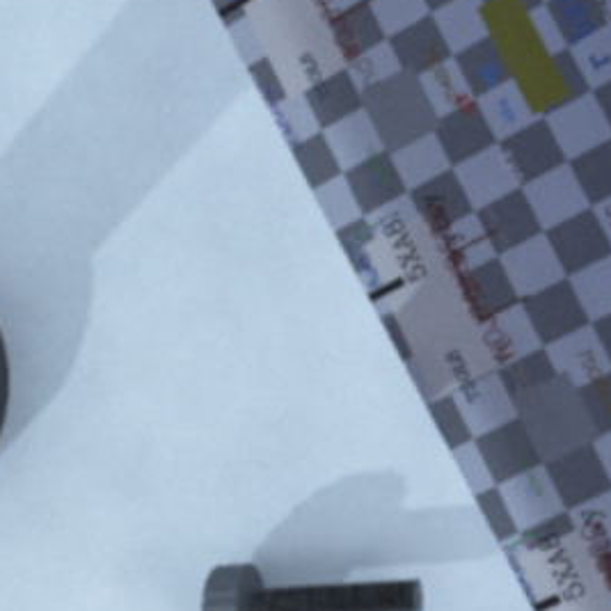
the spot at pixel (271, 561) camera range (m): 0.24
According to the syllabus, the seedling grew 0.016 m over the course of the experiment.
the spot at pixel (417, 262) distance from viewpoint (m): 0.92
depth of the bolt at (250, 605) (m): 0.23
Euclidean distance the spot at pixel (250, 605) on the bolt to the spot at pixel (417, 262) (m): 0.72
